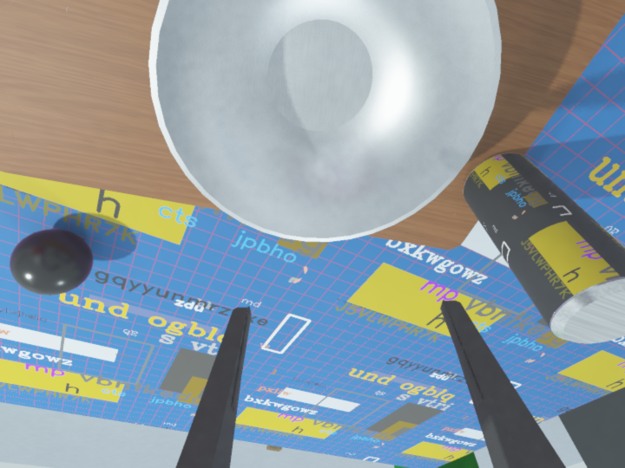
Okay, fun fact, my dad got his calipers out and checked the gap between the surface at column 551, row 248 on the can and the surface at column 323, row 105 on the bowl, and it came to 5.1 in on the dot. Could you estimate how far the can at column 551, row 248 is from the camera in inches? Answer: Depth: 5.8 in.
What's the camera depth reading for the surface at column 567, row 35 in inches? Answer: Depth: 6.5 in.
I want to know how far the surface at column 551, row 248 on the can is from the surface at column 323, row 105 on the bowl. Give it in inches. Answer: From what you told me, 5.1 in.
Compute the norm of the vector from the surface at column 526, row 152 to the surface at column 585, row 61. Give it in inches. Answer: Straight line: 2.1 in.
